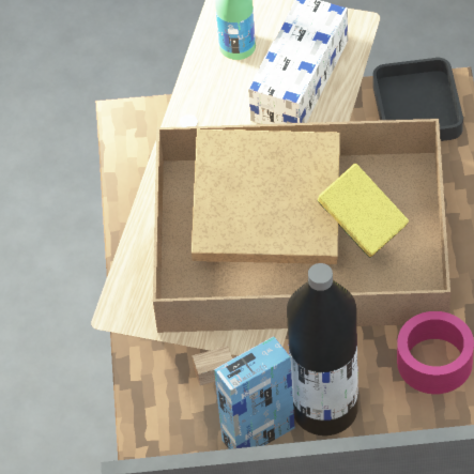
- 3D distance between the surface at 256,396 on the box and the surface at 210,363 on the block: 0.17m
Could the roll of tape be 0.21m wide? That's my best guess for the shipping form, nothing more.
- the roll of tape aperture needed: 0.1m
